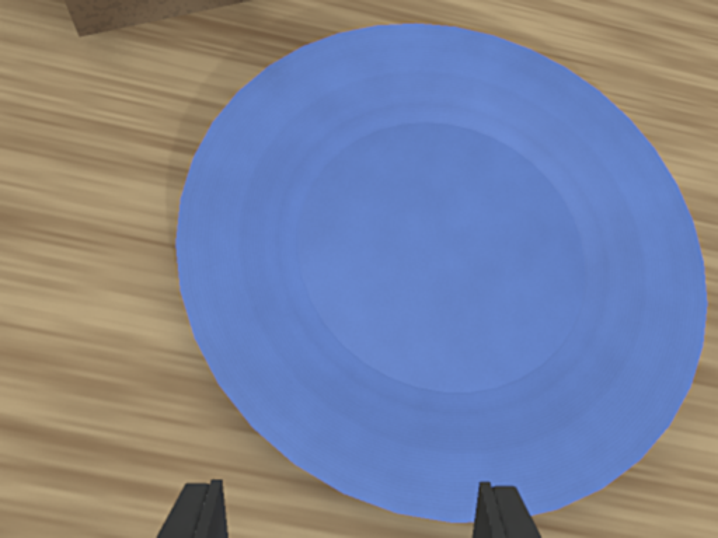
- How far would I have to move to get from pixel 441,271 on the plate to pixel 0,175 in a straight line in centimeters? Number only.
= 20
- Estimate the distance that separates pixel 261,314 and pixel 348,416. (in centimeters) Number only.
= 5.4
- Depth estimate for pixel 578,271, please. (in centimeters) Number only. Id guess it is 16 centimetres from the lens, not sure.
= 28
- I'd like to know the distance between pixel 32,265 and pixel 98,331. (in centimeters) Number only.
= 4.1
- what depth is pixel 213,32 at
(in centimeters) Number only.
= 30.9
